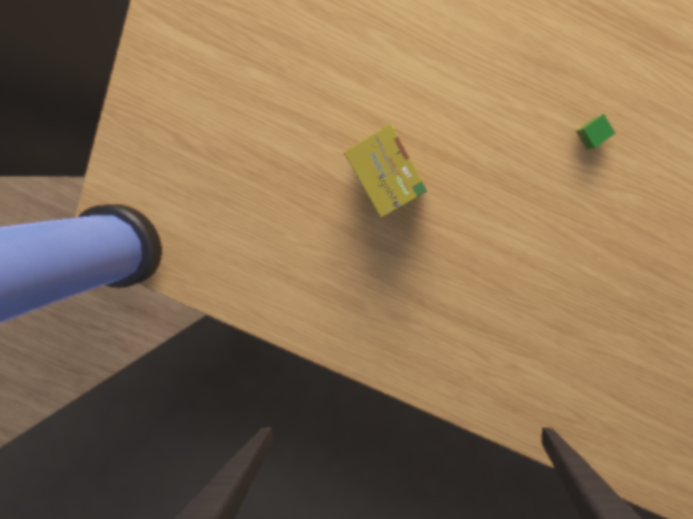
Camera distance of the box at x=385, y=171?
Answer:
Looks like 375mm.
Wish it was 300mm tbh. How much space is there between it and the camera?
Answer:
The box at x=385, y=171 sits about 375mm away.
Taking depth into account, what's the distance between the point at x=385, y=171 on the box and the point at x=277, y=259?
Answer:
Close to 171mm.
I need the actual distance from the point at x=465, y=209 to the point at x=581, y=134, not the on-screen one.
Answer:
My estimate is 131mm.
